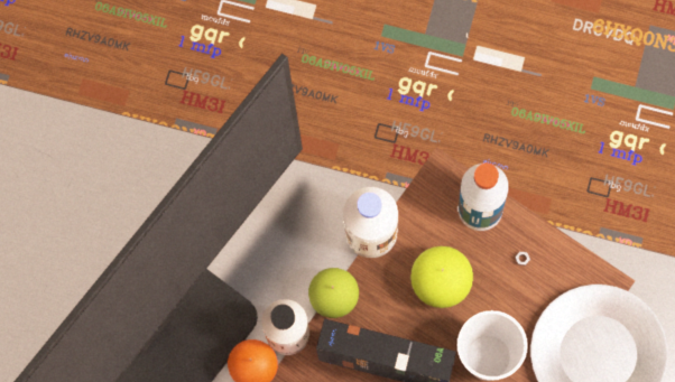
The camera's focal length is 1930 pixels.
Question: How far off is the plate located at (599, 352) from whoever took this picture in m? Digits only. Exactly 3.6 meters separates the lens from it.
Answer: 3.6

